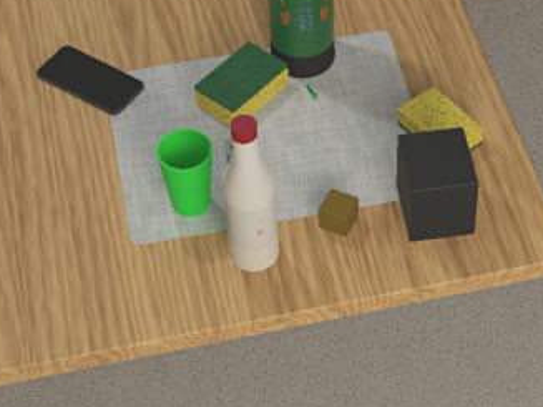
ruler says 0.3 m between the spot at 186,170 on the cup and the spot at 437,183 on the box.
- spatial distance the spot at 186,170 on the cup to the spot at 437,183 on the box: 0.3 m.
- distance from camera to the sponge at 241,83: 2.01 m.
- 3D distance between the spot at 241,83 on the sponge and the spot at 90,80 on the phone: 0.21 m.
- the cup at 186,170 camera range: 1.84 m.
